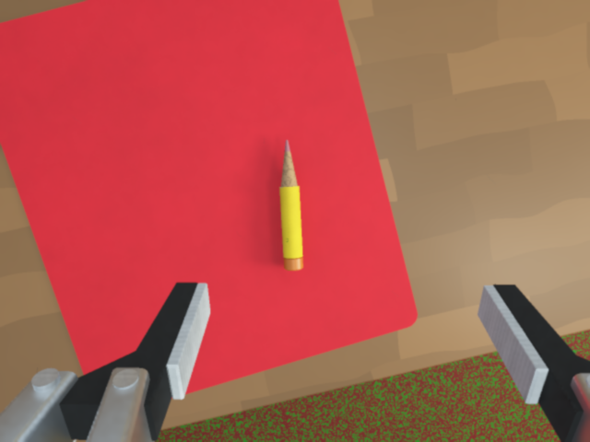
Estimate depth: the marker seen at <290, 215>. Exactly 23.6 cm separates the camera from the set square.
33.1 cm
